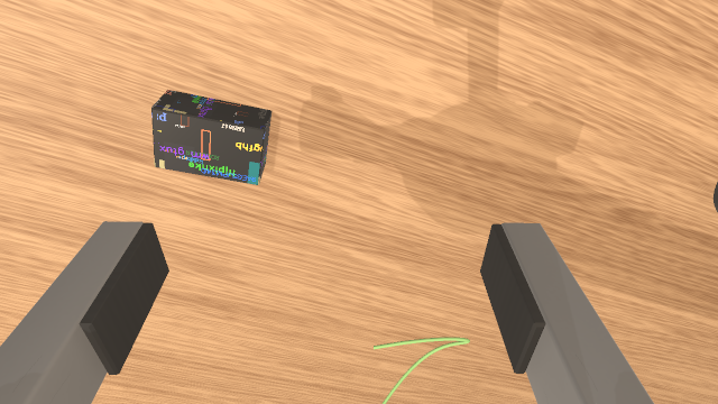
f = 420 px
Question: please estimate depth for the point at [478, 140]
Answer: 28.6 centimetres from the camera.

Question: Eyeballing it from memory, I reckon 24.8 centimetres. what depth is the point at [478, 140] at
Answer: The point at [478, 140] sits about 28.6 centimetres away.

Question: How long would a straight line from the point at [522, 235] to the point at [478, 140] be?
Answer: Straight line: 20.2 centimetres.

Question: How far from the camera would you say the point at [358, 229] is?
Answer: About 32.9 centimetres from the camera.

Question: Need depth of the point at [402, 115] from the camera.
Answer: Roughly 27.4 centimetres.

